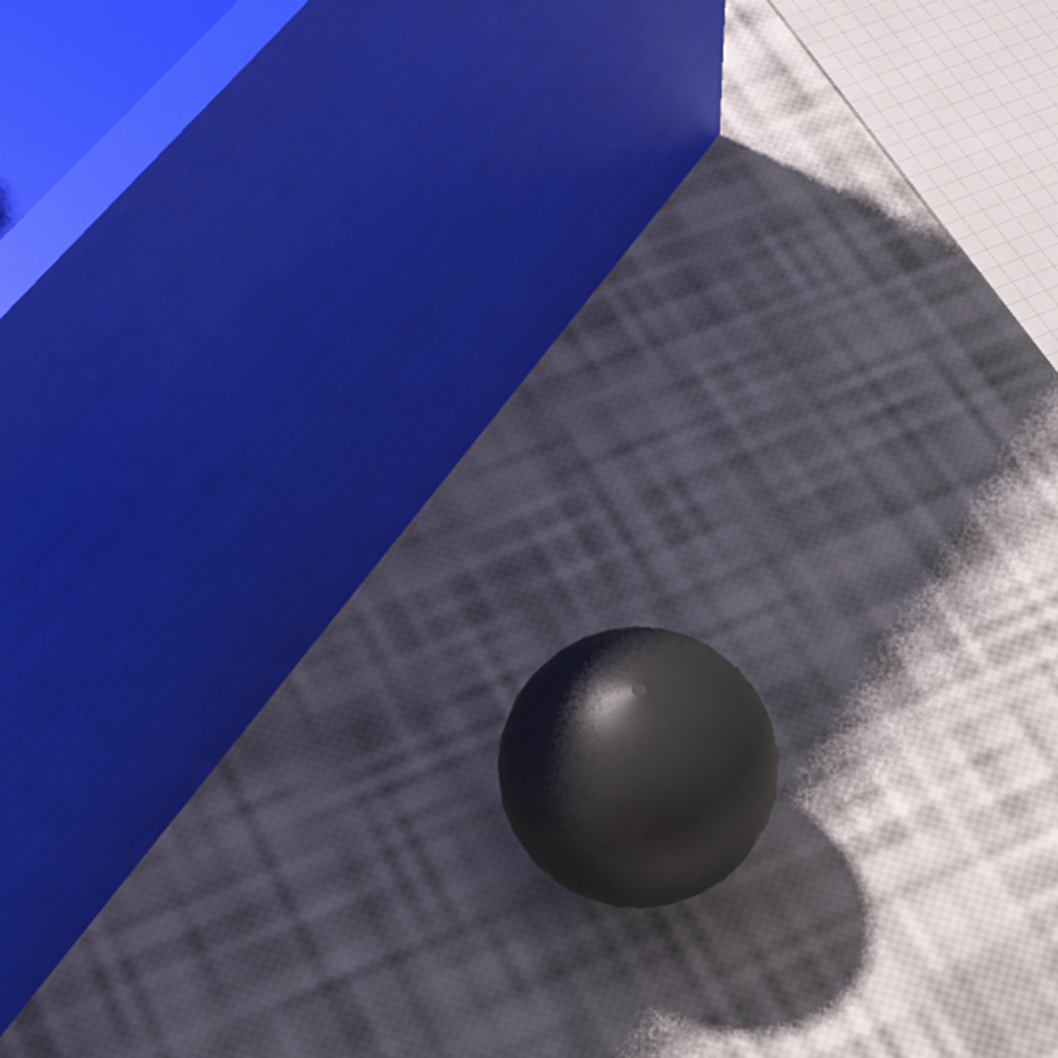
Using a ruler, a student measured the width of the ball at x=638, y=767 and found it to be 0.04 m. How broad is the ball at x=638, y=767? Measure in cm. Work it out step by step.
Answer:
True size ≈ 4.0 cm (your figure)
No estimate is needed, so the answer is 4.0 cm.
